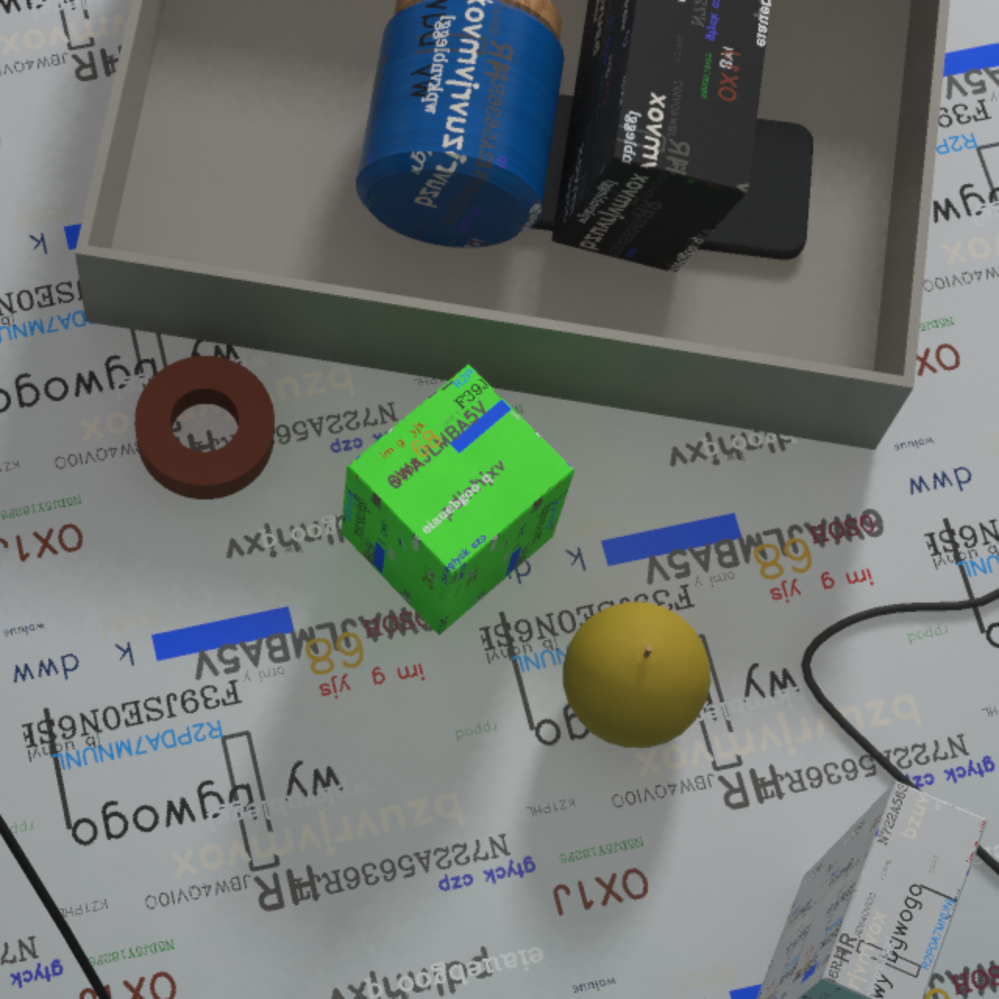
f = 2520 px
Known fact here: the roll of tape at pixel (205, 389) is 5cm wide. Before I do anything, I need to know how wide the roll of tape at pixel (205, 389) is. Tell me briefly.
For the roll of tape at pixel (205, 389), the width is 5cm.
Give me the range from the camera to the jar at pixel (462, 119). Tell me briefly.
The range from the camera to the jar at pixel (462, 119) is 89.5cm.
